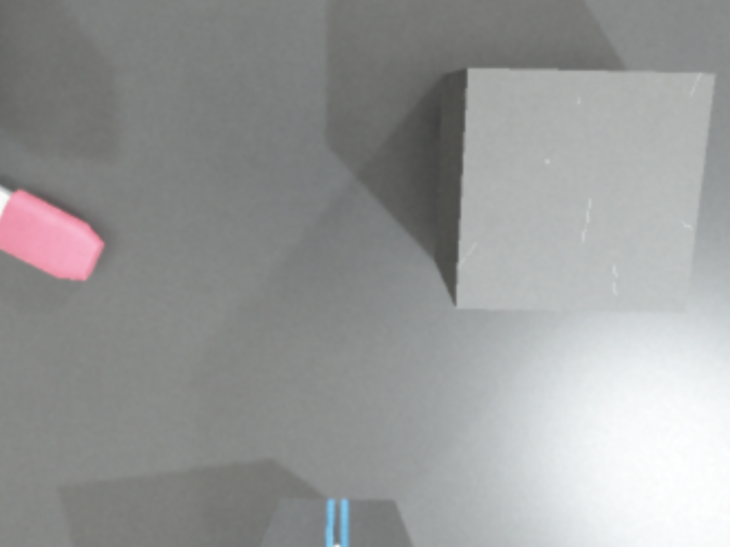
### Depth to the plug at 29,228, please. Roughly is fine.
21 centimetres

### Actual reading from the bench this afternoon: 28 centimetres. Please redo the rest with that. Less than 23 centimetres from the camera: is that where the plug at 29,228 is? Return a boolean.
false

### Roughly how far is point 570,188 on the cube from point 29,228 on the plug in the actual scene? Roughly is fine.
18 centimetres

